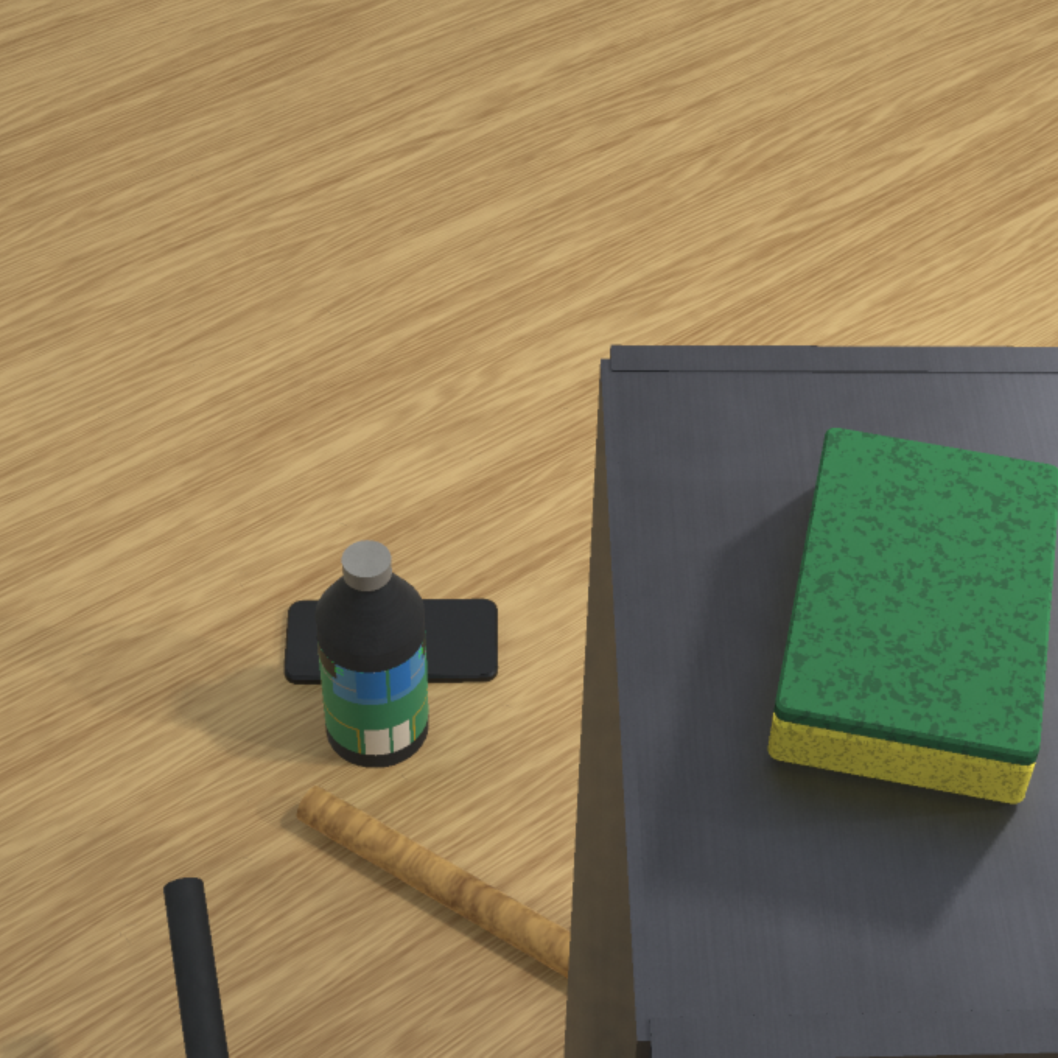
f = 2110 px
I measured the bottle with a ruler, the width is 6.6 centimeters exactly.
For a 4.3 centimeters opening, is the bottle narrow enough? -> no
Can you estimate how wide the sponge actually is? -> approx. 7.2 centimeters
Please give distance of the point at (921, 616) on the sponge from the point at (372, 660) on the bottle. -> approx. 76.3 centimeters
